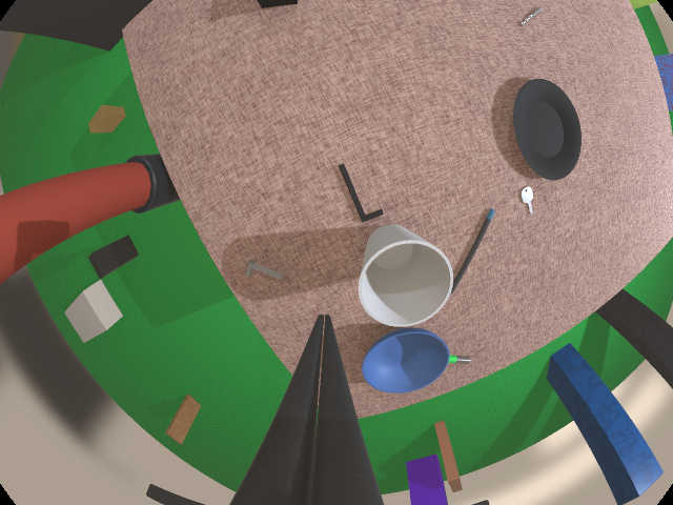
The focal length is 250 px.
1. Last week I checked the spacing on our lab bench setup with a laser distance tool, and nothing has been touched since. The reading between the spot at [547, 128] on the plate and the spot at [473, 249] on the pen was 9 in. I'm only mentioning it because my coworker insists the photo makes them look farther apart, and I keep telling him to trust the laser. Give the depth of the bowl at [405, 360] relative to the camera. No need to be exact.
The depth is 16 in.
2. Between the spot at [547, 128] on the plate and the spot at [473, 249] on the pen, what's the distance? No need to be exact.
It's 9 in, as stated.
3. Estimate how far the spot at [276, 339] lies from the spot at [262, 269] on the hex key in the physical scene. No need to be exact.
It comes to 5 in.
